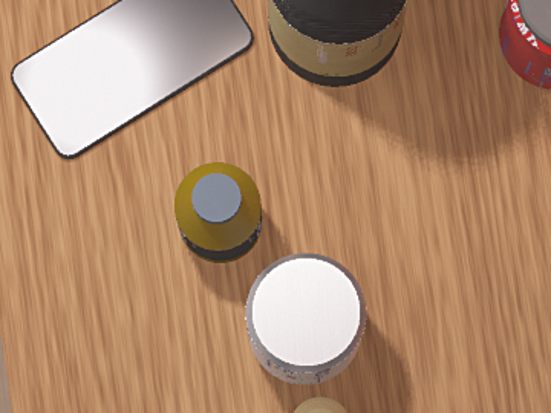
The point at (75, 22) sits 6.7 ft from the camera.
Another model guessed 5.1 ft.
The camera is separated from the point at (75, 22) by 6.7 ft.
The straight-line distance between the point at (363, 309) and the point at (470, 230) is 0.5 ft.
